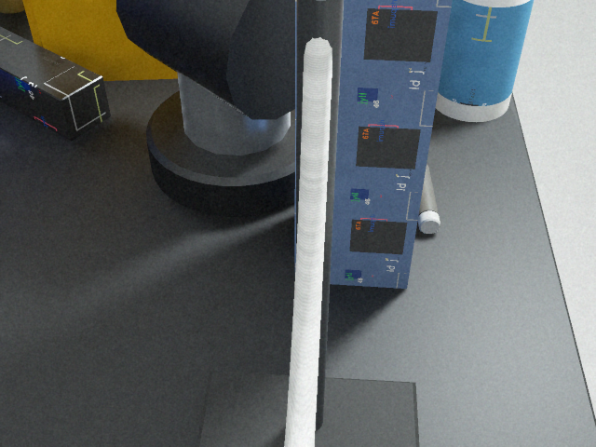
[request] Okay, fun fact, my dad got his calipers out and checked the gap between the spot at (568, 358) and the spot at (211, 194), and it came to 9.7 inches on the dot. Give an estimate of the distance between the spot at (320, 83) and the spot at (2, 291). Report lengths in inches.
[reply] 12.6 inches
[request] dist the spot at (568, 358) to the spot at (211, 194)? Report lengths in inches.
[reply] 9.7 inches
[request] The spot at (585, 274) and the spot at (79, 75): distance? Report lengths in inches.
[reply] 49.7 inches
